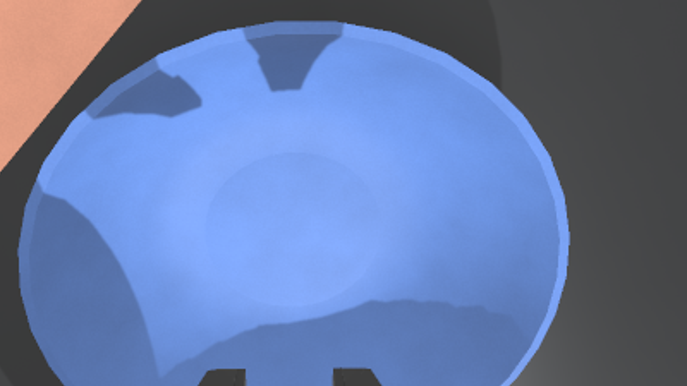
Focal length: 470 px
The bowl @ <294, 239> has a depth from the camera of 7 inches.
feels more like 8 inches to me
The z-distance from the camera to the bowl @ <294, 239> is 7 inches.
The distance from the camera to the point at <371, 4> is 6 inches.
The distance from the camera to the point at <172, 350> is 7 inches.
